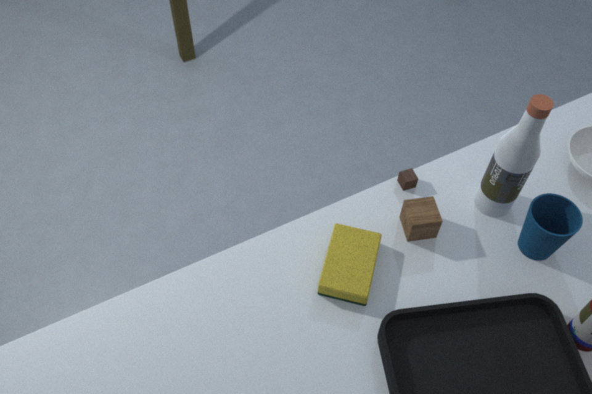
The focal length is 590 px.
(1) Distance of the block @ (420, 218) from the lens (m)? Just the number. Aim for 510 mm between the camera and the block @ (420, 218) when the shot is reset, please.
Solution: 0.894
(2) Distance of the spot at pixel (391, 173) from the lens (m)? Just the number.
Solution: 1.857
